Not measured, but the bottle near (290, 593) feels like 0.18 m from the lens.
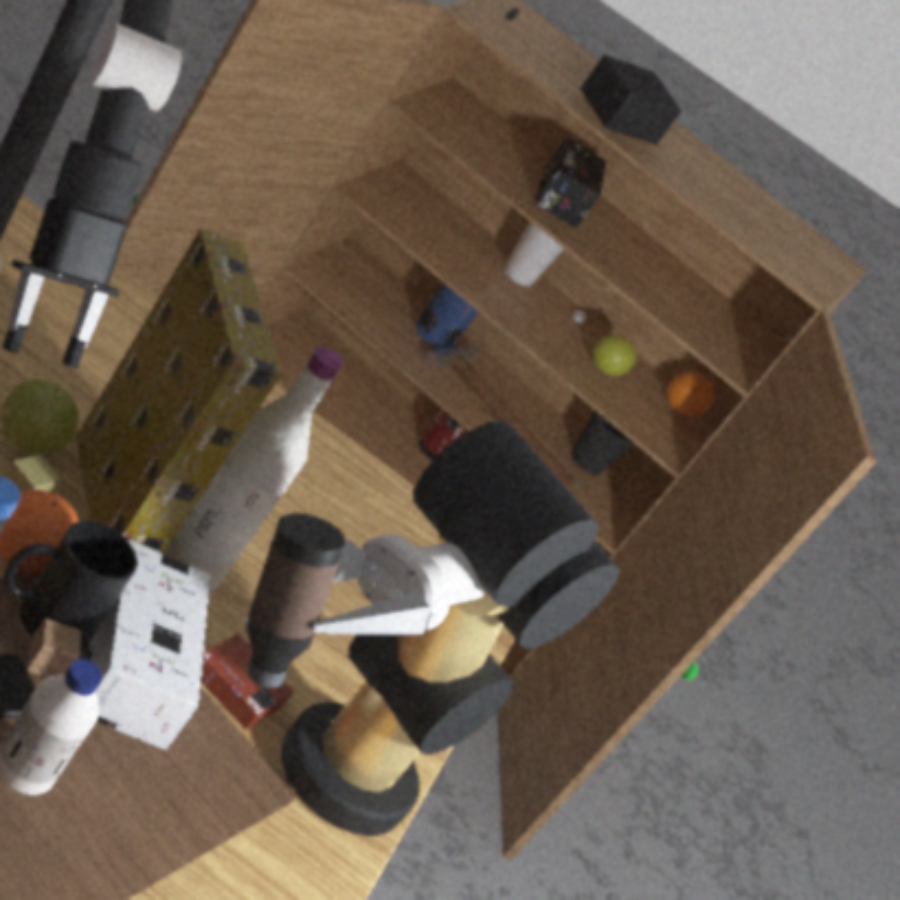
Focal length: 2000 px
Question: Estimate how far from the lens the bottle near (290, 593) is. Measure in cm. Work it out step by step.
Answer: Actual span: about 14.2 cm
Edges: (260, 684), (317, 516)
Span in the image = sqrt((317 - 260)^2 + (684 - 516)^2) = 177 px
Depth = focal length * actual span / span in the image = 2000 * 14.2 / 177 = 160.5 cm
